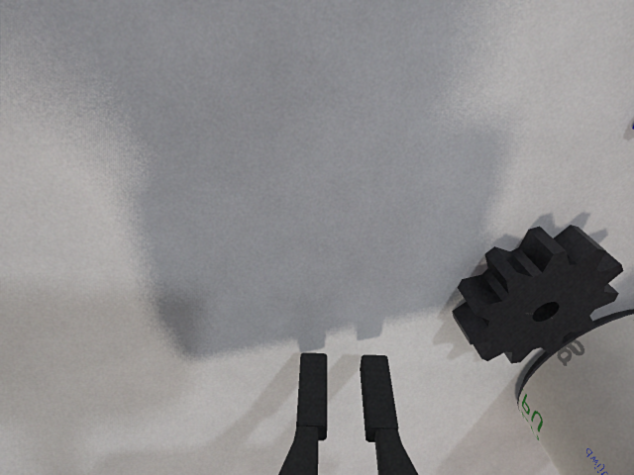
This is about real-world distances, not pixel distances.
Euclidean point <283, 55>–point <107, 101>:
0.03 metres
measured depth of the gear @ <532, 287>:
0.12 metres
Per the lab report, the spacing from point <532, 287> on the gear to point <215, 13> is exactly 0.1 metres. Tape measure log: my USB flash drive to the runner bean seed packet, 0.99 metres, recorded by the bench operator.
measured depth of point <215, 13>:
0.07 metres
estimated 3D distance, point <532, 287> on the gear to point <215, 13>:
0.1 metres
